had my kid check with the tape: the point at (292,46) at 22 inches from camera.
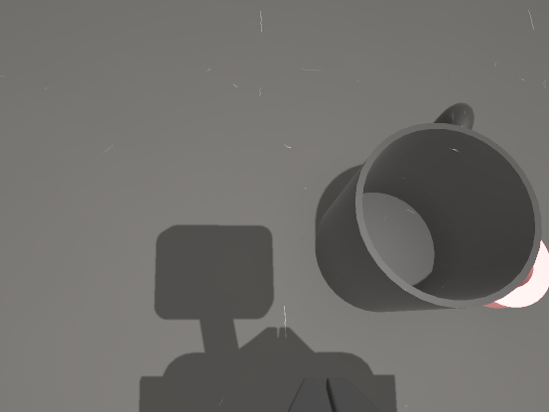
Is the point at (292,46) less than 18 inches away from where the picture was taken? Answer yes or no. No
